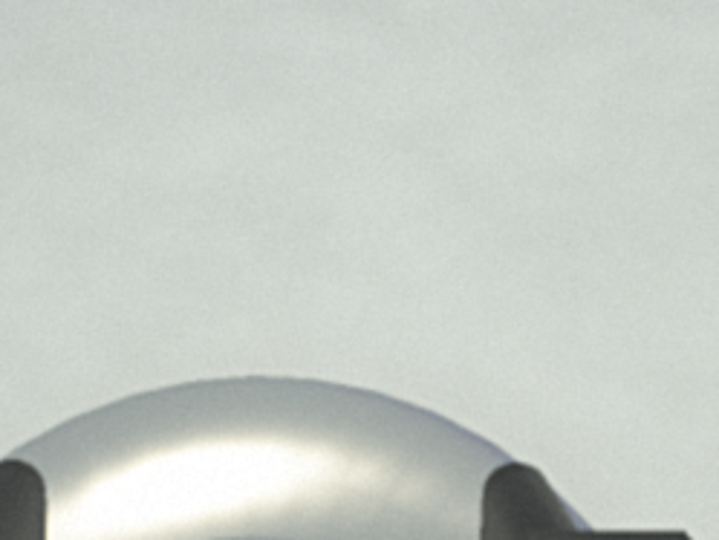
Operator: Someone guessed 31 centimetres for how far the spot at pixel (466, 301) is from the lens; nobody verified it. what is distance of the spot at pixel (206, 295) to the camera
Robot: Its depth is about 32 centimetres.
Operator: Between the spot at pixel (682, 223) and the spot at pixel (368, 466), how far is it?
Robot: Around 14 centimetres.
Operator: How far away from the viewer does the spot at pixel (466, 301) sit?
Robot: 32 centimetres or so.
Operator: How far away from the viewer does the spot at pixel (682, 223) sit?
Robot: Looks like 34 centimetres.
